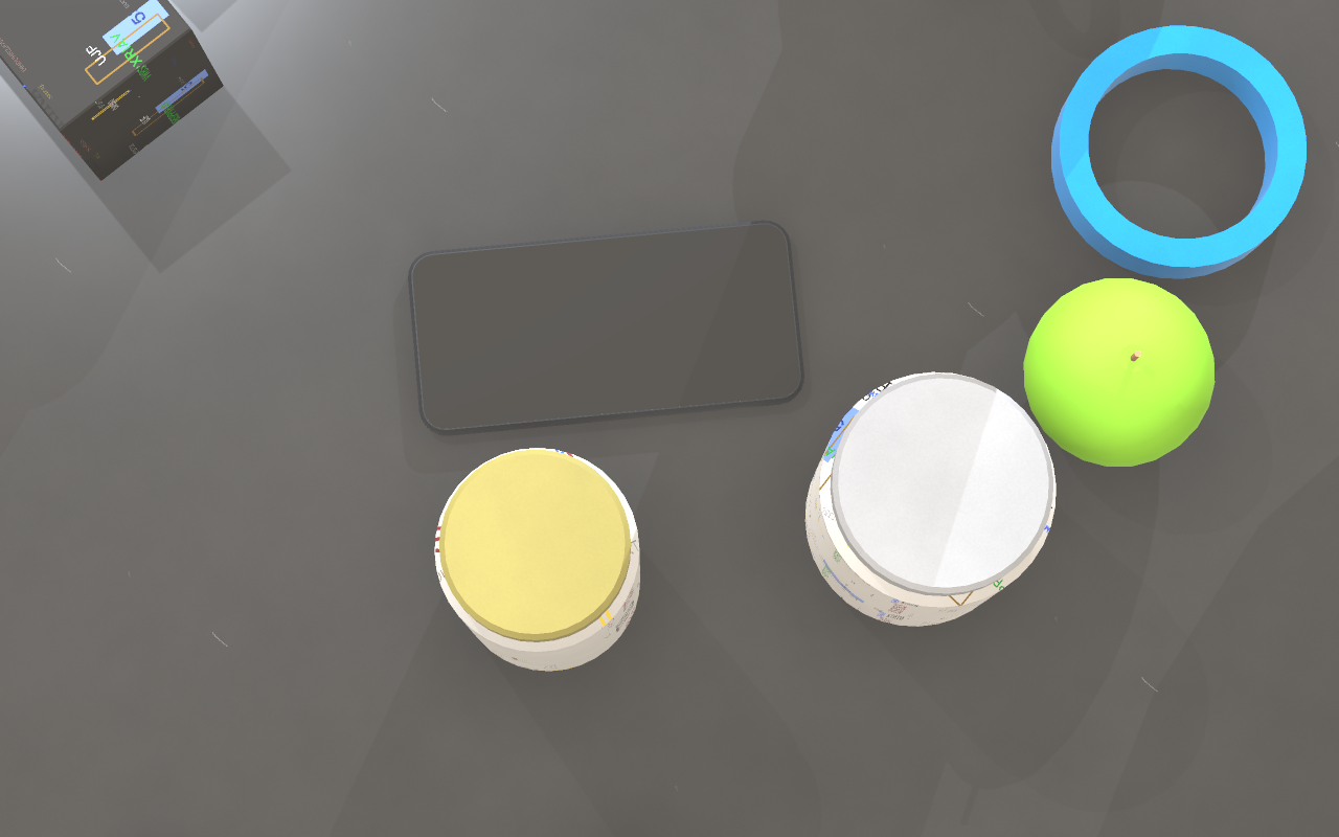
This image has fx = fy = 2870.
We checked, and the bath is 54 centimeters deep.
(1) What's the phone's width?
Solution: Roughly 7.5 centimeters
